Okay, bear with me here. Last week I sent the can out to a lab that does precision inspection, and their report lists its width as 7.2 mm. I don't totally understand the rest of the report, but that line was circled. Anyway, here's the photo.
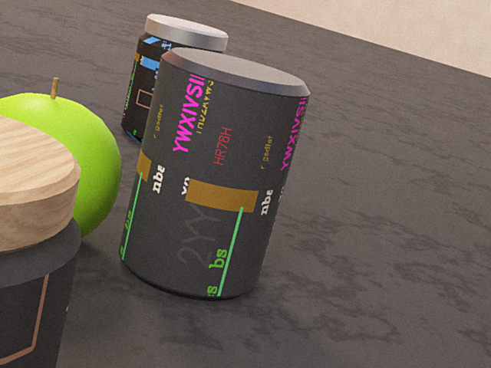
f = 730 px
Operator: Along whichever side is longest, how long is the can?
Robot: 12.2 centimetres
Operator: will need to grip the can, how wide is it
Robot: That 7.2 mm doesn't fit this picture. I'd estimate 7.2 centimetres.
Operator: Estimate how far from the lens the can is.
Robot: 33.1 centimetres
